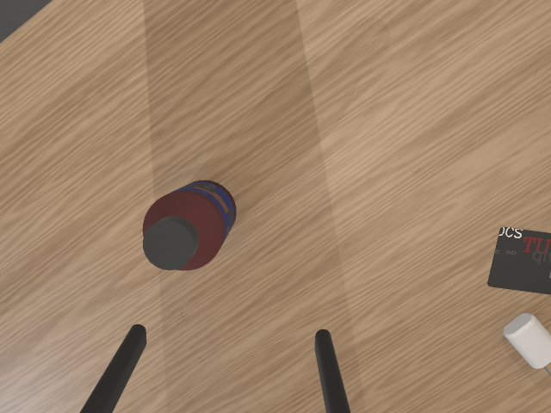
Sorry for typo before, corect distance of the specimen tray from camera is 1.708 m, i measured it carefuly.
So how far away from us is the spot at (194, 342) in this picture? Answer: ~0.362 m.
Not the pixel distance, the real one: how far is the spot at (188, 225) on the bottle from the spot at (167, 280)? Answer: ~0.136 m.
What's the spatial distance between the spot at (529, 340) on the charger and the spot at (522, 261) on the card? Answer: ~0.067 m.
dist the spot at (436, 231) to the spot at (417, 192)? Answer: ~0.038 m.
